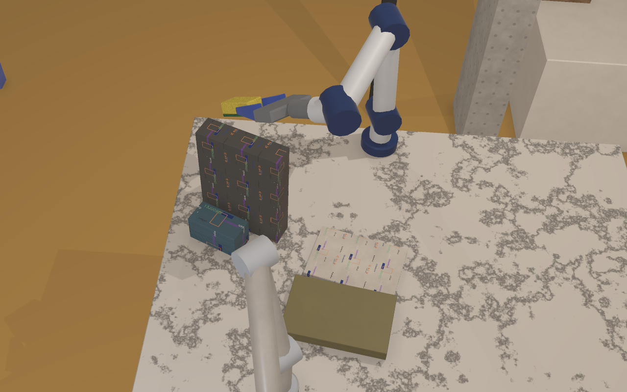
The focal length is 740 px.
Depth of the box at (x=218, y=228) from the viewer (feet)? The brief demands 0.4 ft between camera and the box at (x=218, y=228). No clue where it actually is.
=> ~5.7 ft
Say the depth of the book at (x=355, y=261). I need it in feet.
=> ~5.8 ft
